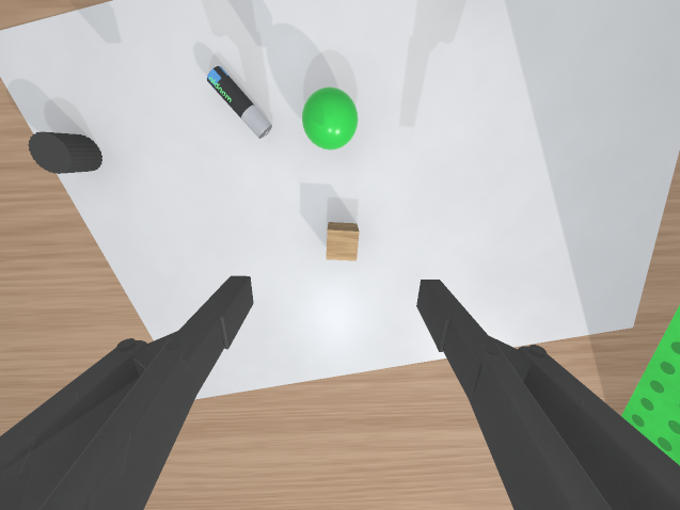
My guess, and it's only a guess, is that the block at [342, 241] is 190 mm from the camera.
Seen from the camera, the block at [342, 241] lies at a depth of 213 mm.
